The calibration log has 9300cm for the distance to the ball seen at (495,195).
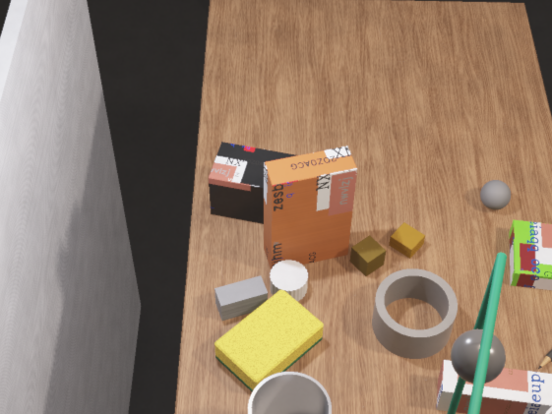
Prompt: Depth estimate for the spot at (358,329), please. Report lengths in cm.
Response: 115cm.

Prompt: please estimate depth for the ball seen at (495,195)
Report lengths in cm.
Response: Roughly 124cm. The 9300cm figure must have the wrong number or unit.

